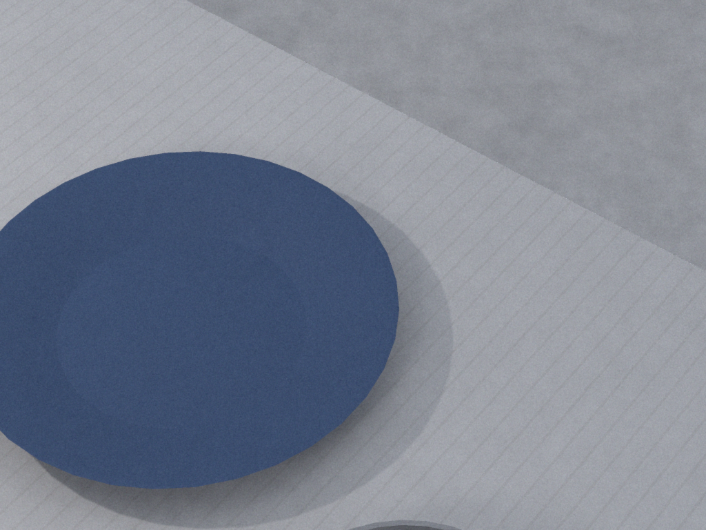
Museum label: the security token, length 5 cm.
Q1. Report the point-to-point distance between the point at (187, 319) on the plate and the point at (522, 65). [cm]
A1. ~163 cm

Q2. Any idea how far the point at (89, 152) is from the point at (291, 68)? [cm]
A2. ~15 cm

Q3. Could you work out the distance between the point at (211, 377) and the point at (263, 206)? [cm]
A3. ~13 cm

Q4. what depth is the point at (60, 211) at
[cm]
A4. ~101 cm

